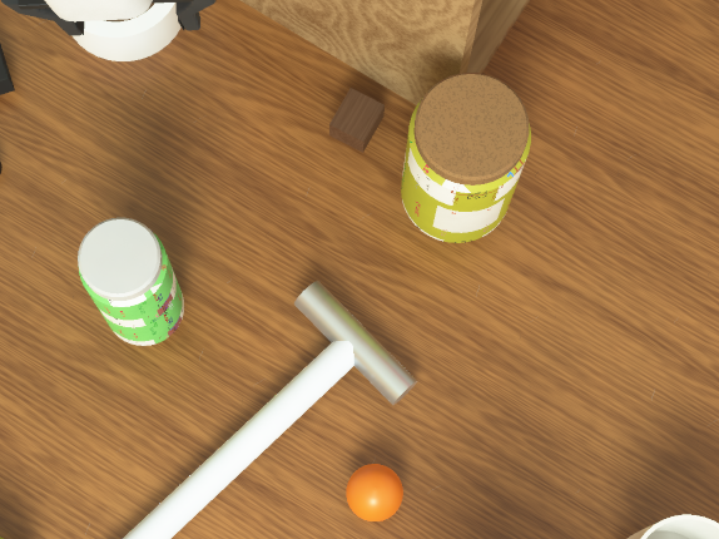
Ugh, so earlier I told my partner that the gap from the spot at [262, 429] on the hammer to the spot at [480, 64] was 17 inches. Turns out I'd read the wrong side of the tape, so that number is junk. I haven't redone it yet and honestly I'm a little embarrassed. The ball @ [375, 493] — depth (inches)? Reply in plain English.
43.6 inches.

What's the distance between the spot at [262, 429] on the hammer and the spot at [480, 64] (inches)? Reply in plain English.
approx 13.6 inches

